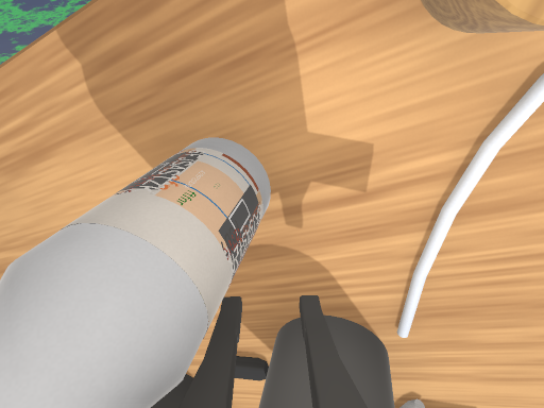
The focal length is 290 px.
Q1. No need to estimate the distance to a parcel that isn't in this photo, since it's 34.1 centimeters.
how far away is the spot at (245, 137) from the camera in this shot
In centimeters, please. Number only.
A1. 12.8

